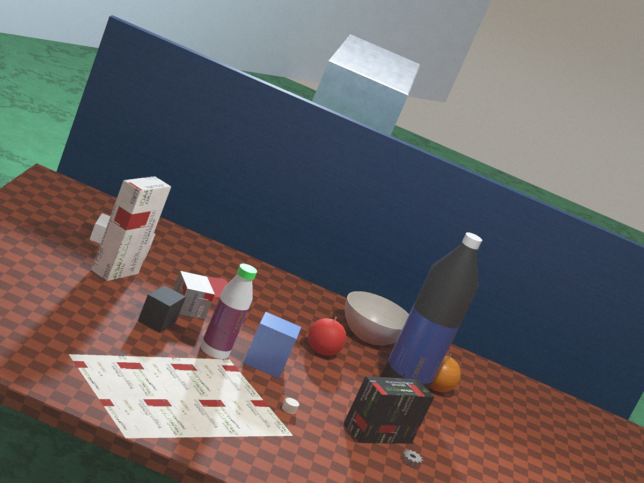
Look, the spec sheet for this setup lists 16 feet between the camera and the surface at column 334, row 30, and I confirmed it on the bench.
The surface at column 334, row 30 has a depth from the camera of 16 feet.
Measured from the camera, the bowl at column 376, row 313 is 5.8 feet away.
